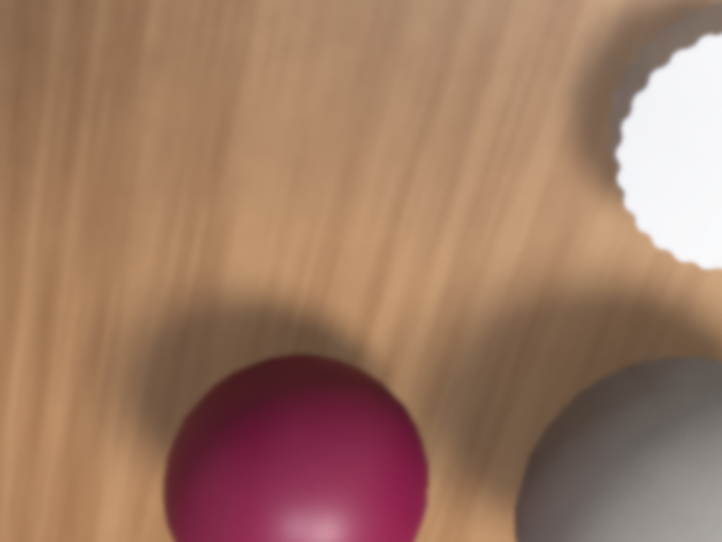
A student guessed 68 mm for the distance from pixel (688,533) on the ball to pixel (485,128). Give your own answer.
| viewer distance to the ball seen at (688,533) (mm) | 153 |
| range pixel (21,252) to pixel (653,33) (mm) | 109 |
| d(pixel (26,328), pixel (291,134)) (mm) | 60 |
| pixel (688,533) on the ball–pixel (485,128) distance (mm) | 70 |
